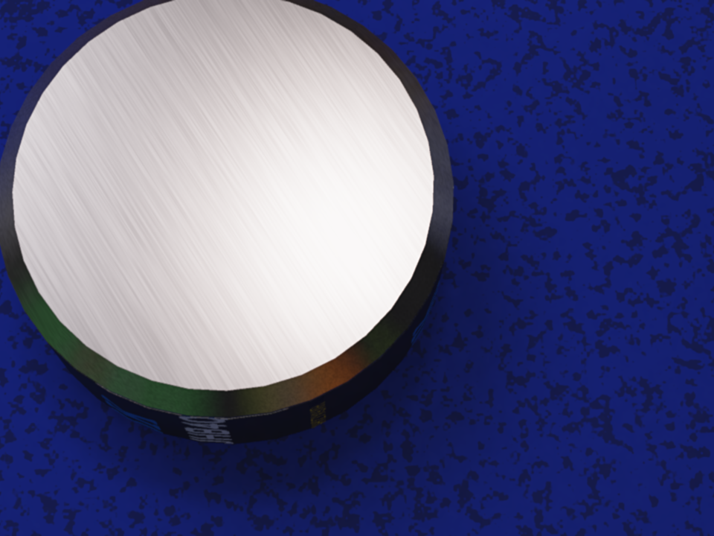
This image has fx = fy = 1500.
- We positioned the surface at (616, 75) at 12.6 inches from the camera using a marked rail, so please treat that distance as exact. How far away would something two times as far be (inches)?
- It works out to 25.2 inches.
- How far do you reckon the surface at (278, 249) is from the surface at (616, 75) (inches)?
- Straight line: 3.6 inches.
